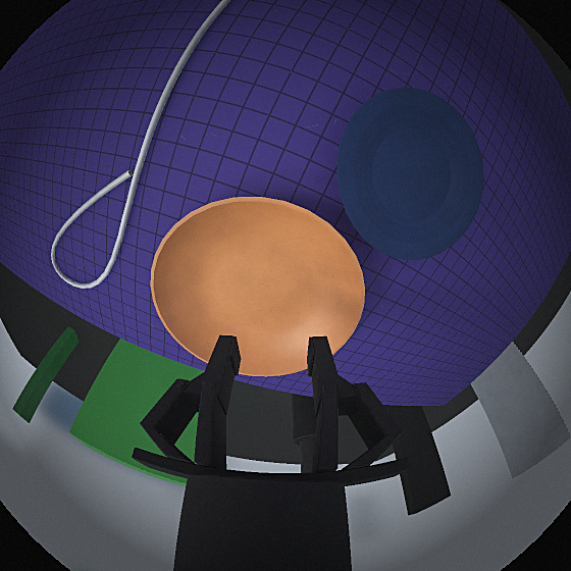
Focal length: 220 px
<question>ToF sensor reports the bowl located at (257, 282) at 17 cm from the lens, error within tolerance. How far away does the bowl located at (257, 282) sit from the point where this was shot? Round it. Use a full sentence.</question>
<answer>The bowl located at (257, 282) has a depth from the camera of 17 cm.</answer>
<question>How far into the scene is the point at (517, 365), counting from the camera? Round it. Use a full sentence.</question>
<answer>The range from the camera to the point at (517, 365) is 77 cm.</answer>
